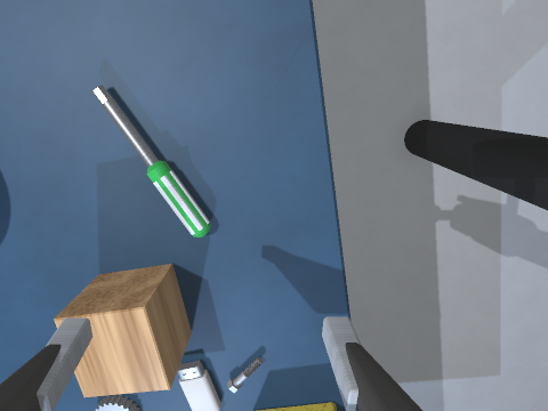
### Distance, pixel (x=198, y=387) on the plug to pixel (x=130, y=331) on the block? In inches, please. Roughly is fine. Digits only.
4

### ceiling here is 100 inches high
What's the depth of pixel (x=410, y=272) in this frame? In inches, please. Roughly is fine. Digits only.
41

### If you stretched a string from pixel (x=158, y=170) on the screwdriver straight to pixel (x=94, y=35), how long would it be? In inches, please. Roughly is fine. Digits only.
4

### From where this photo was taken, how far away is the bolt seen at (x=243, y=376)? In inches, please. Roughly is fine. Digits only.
11

